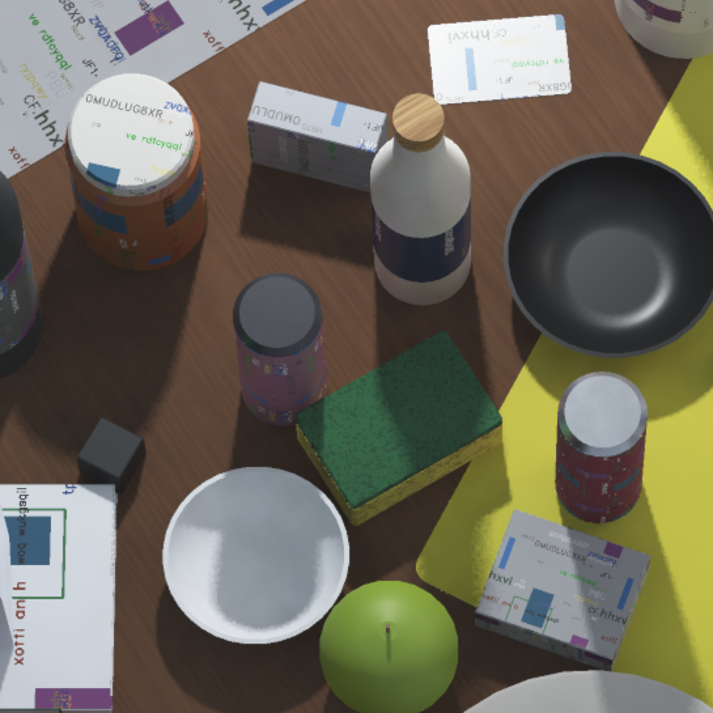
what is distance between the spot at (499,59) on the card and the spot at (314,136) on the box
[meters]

0.15m

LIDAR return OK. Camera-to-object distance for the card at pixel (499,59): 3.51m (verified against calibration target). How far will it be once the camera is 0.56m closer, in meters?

2.95m

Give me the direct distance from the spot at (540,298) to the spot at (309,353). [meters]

0.19m

